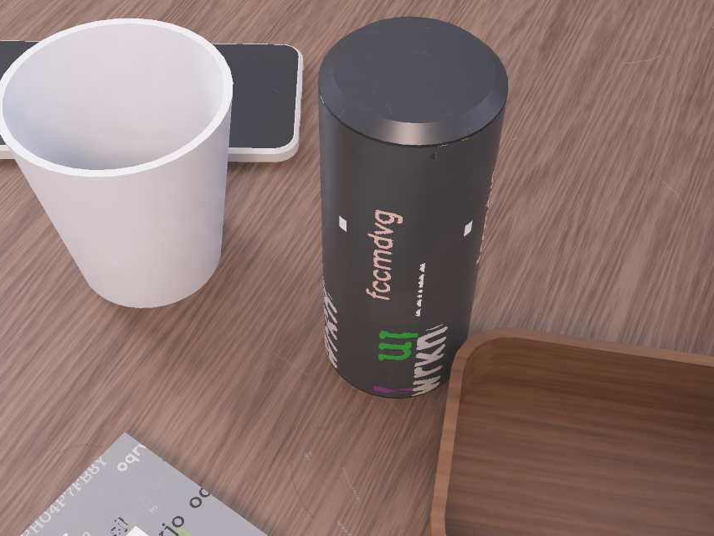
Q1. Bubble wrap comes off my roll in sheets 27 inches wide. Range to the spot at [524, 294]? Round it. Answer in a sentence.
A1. The camera is separated from the spot at [524, 294] by 16 inches.

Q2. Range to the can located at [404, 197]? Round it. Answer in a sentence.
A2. Along the camera's viewing axis, the can located at [404, 197] is 11 inches out.

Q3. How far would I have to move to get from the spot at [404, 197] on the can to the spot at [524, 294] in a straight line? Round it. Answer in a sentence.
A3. Going straight from the spot at [404, 197] on the can to the spot at [524, 294] covers 5 inches.

